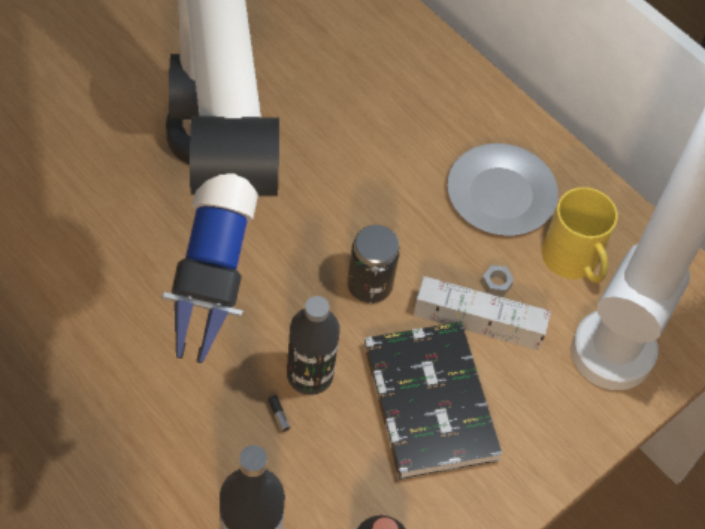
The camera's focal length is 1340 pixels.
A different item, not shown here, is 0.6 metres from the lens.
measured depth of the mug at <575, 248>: 1.9 metres
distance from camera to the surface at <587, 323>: 1.9 metres
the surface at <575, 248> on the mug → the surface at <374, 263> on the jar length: 0.3 metres
